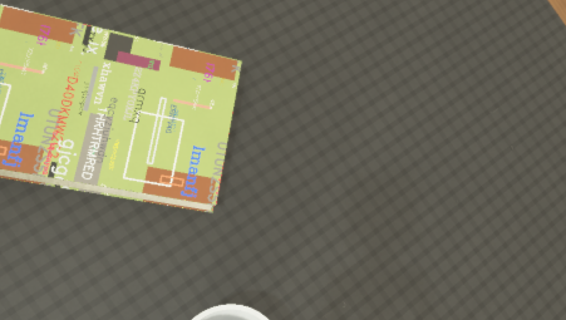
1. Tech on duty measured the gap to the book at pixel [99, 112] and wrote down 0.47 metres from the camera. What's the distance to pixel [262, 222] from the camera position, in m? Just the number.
0.502
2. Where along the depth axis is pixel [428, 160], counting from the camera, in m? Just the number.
0.543
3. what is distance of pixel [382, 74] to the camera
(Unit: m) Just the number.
0.555
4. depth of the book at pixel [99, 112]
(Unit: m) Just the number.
0.47
